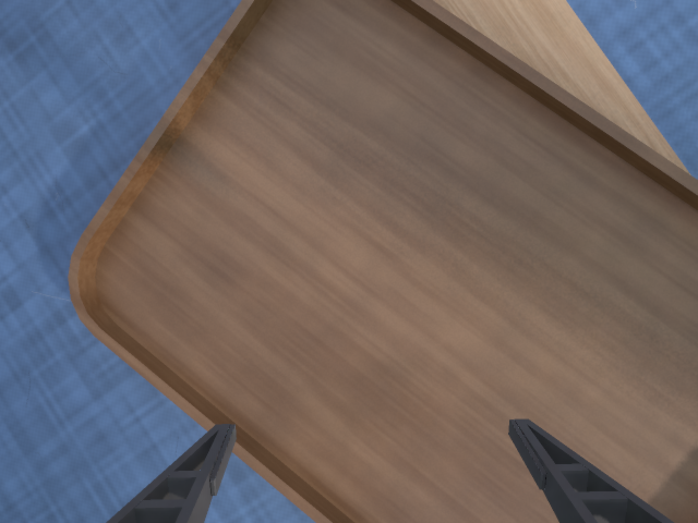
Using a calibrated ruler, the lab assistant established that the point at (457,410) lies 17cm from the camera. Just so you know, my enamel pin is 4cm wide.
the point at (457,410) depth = 17cm
